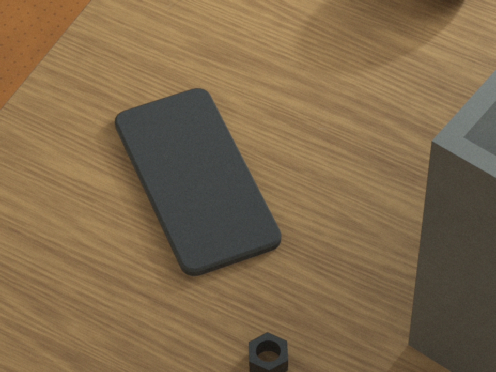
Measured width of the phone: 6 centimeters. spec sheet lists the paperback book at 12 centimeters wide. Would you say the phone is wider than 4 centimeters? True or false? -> true
